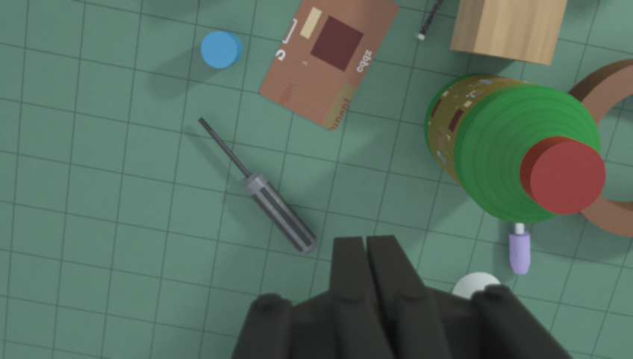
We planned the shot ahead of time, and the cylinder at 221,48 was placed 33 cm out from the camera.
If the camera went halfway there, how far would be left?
16.5 cm
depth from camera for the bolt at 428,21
roughly 34.7 cm
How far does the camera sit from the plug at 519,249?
roughly 37.4 cm
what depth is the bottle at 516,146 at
roughly 25 cm
